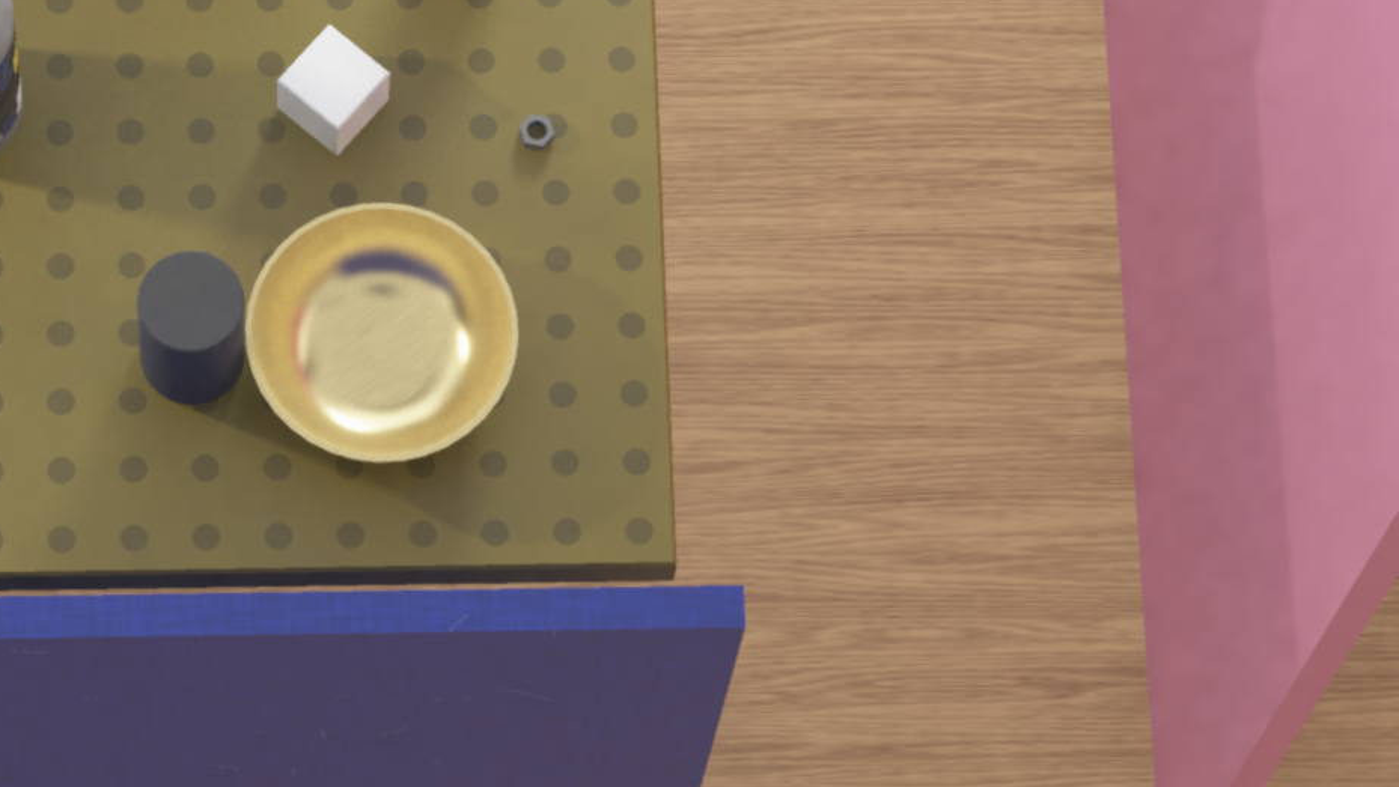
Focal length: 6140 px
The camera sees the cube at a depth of 3.1 m.
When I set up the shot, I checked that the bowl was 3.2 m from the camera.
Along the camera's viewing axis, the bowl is 3.2 m out.
